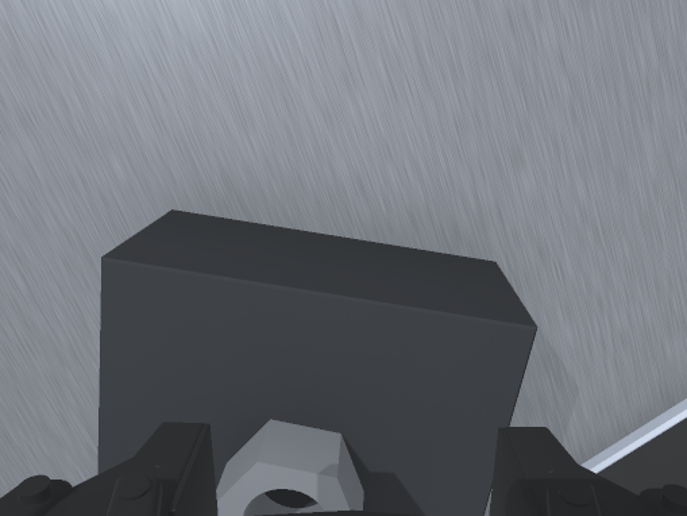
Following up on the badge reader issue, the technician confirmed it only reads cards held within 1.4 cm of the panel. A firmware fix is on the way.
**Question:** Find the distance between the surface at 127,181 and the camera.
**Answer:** 21.7 cm or so.

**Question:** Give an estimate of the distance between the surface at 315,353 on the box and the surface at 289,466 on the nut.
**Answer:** roughly 3.2 cm

